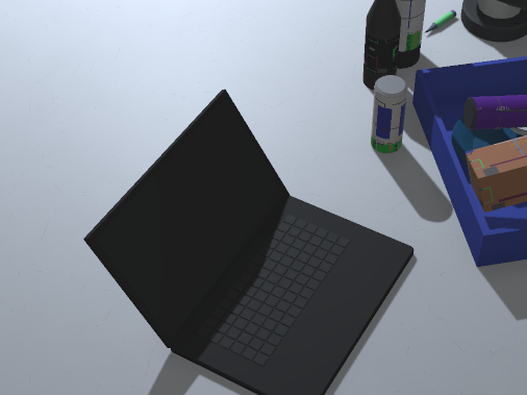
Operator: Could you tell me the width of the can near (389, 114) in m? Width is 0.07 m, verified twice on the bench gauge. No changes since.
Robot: It's 0.07 m.
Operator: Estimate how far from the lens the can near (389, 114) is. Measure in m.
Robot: 2.15 m from the camera.
